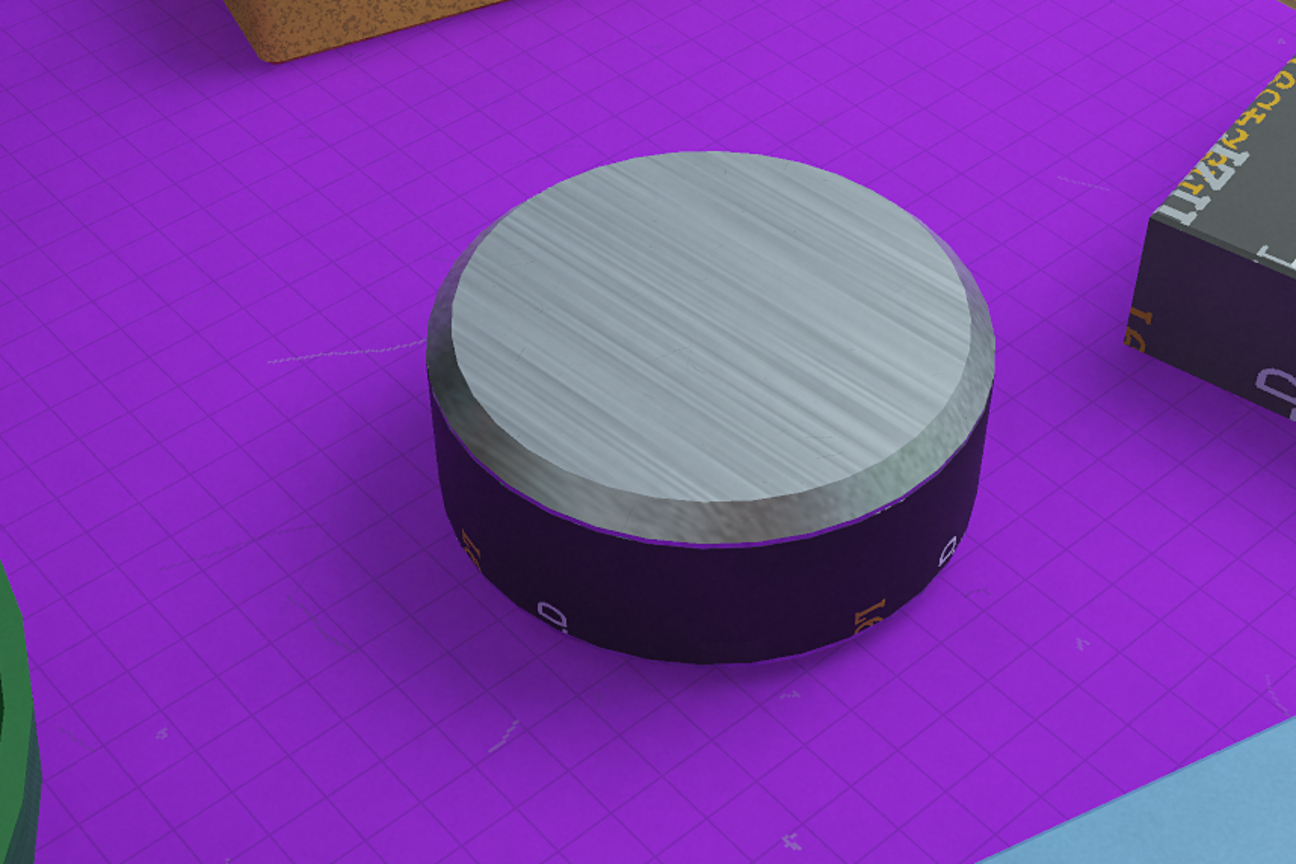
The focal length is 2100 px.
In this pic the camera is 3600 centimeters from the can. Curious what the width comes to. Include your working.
3600 centimeters can't be right, so I'll go by the picture.
Distance from the camera ≈ 30.3 cm
Opposite edges: (431, 410), (988, 410)
Apparent size = 988 - 431 = 557 px
Real size = distance from the camera · apparent size / focal length = 30.3 · 557 / 2100 = 8.0 cm
